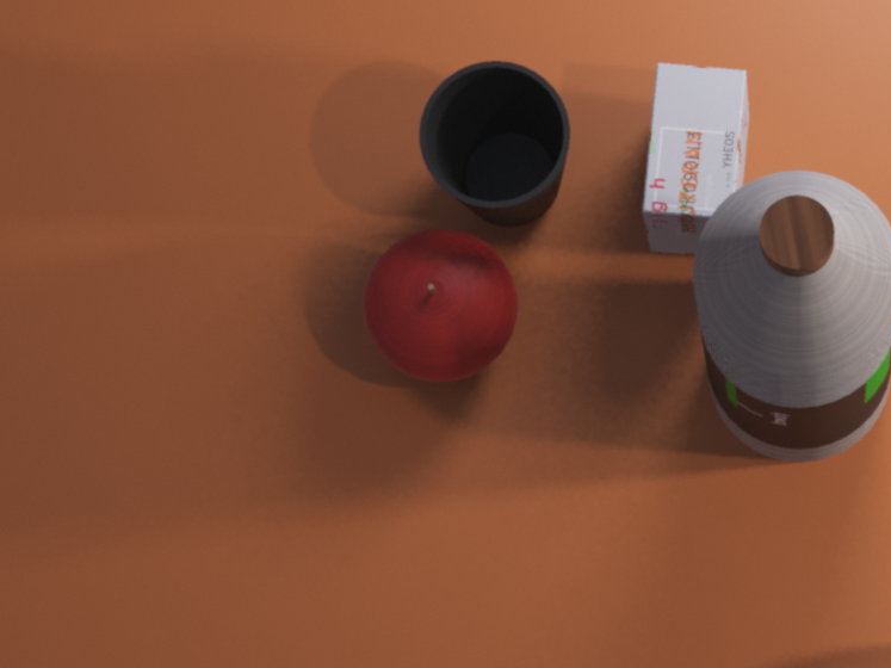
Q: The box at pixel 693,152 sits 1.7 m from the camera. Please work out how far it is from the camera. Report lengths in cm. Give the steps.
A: Depth ≈ 170.0 cm (your figure)
No estimate is needed, so the answer is 170.0 cm.
